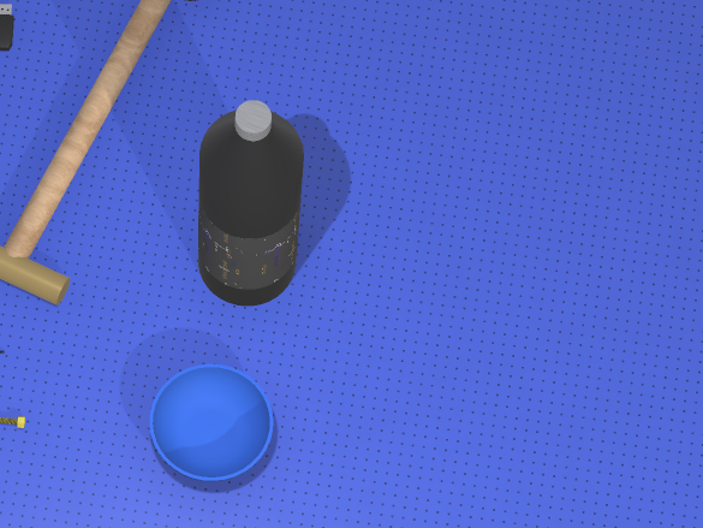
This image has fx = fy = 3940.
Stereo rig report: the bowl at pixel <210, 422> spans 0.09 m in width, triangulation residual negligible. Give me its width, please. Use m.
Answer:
0.09 m
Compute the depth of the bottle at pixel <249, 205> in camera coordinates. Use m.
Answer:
2.77 m
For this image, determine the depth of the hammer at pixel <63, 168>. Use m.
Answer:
2.97 m
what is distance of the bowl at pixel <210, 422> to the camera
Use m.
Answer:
2.91 m
